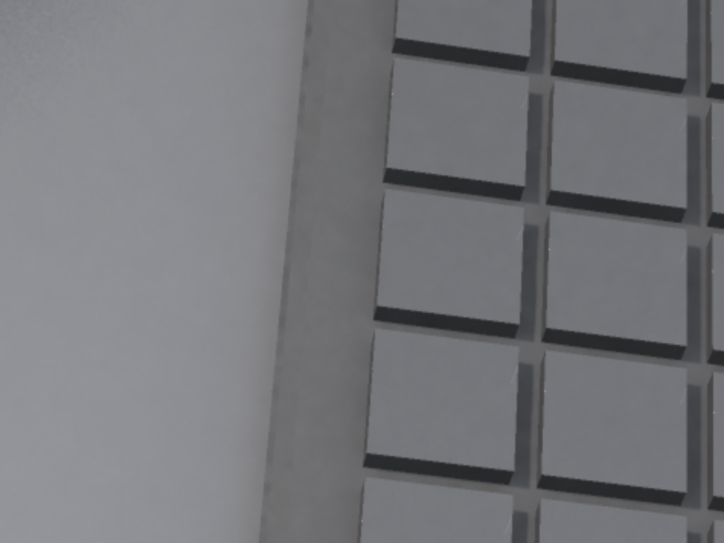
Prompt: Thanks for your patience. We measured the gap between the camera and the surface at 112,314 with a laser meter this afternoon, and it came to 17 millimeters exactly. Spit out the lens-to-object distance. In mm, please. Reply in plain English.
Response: It looks closer to 369 millimeters, so I'd double-check that 17 millimeters.

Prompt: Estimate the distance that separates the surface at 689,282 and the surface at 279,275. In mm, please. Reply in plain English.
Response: approx 48 millimeters

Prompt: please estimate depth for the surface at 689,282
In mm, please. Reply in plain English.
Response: Depth: 366 millimeters.

